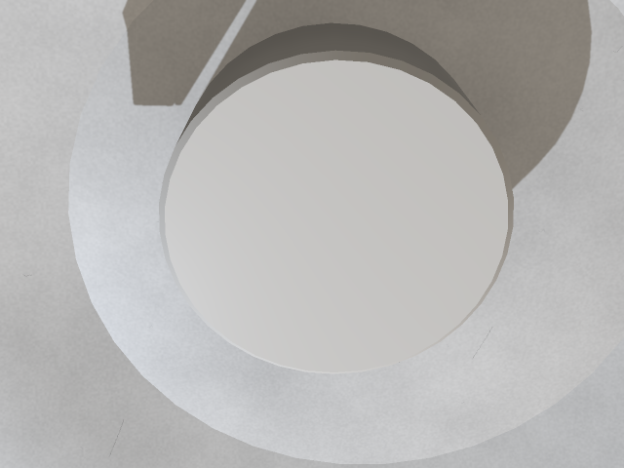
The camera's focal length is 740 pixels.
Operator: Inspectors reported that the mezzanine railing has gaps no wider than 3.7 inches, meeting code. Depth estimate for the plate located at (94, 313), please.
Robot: ~6.8 inches.
